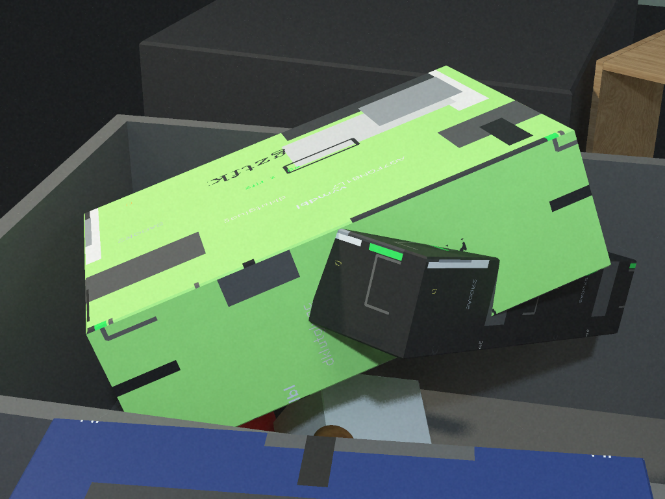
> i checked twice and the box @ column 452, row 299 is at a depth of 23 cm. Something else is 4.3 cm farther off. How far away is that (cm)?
27.3 cm
